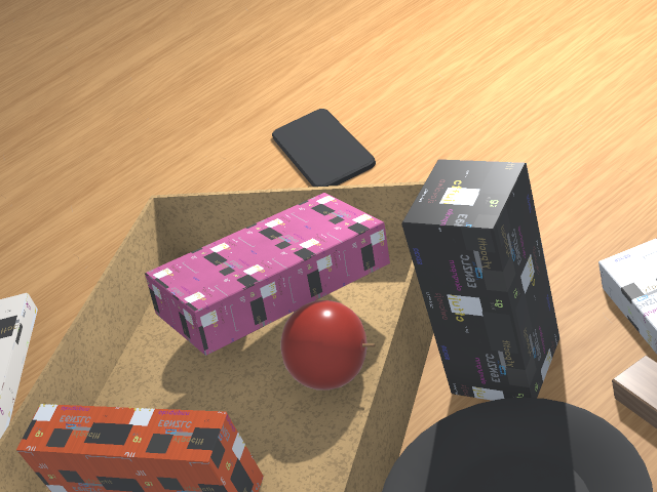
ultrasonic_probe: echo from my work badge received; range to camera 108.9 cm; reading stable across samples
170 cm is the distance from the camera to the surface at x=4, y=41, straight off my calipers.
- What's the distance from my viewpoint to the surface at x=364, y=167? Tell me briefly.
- It's 113.1 cm away.
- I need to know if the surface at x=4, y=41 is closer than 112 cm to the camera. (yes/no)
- no
